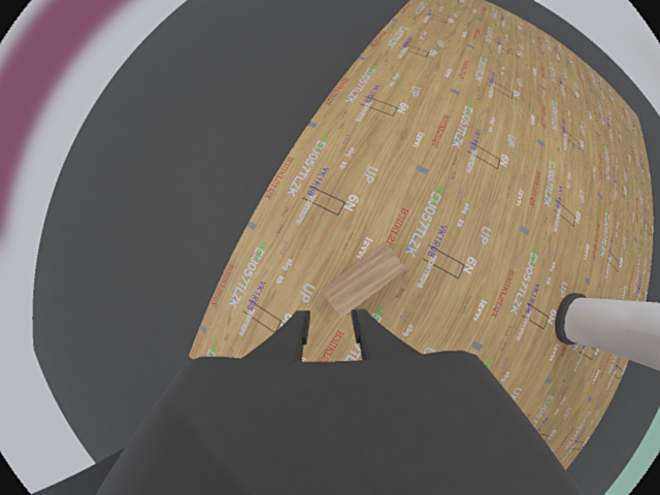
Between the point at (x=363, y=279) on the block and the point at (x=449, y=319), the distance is 139 mm.
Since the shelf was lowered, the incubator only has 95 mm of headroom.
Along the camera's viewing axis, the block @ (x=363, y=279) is 291 mm out.
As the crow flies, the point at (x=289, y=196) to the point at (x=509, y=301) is 374 mm.
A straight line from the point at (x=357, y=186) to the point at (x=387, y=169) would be 52 mm long.
